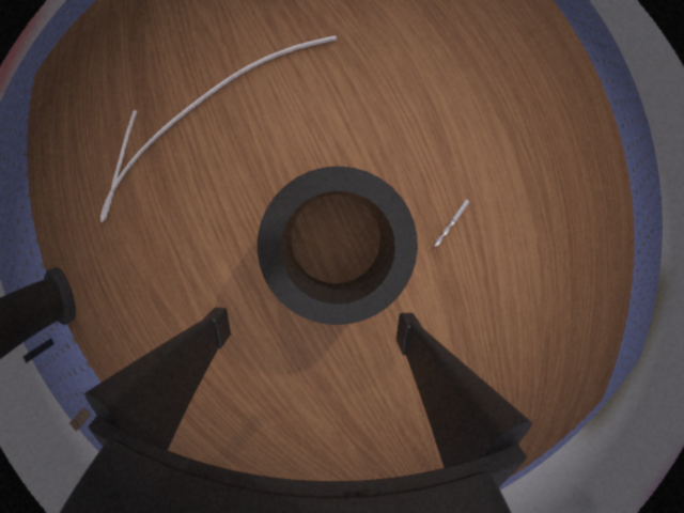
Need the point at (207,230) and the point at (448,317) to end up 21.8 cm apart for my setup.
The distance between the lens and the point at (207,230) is 19.6 cm.
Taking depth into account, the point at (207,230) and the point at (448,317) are 24.7 cm apart.
